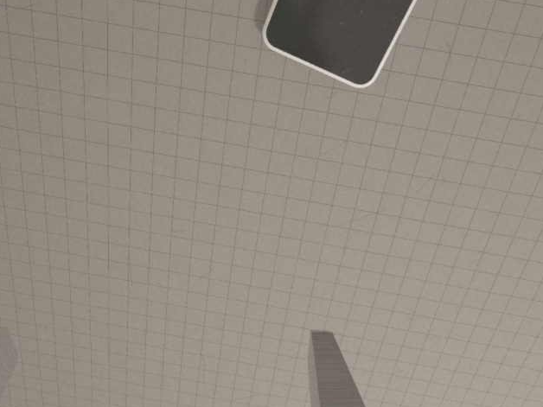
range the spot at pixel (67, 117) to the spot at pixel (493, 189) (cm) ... 27.3
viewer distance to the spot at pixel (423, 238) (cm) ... 31.9
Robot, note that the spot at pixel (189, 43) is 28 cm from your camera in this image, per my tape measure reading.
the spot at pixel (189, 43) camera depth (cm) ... 28
